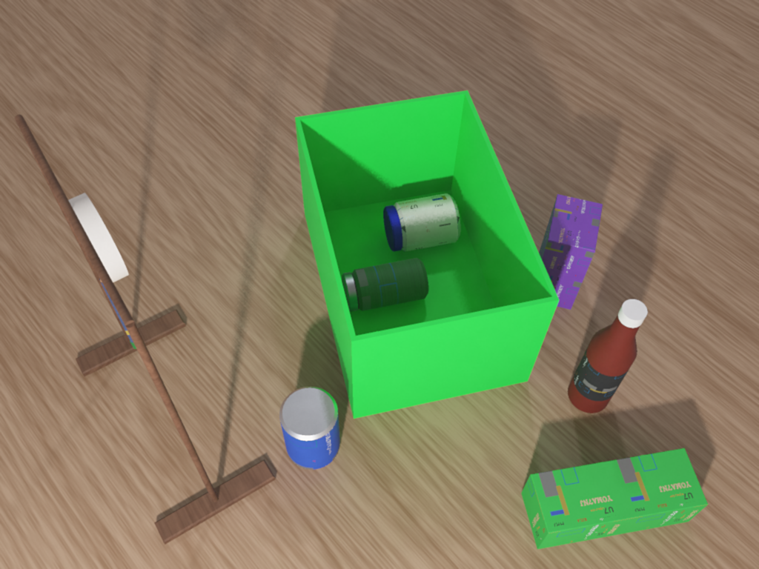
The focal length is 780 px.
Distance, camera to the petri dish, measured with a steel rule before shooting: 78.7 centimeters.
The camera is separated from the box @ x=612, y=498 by 96.3 centimeters.
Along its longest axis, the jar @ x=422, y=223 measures 11.8 centimeters.
